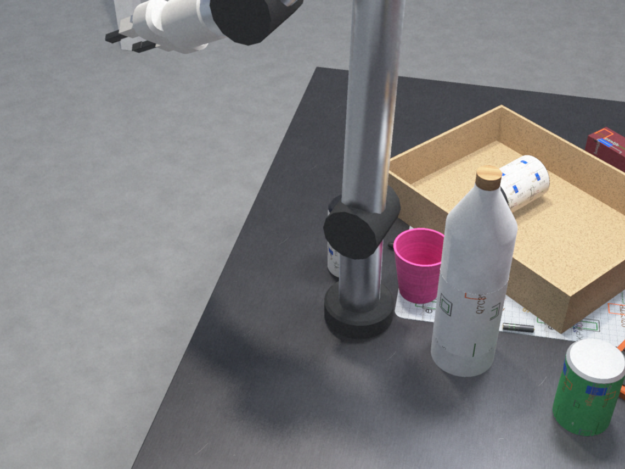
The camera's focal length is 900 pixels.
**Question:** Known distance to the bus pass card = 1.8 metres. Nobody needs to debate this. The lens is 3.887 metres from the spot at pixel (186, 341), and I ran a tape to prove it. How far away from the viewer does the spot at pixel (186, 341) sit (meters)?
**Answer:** 3.887 metres.

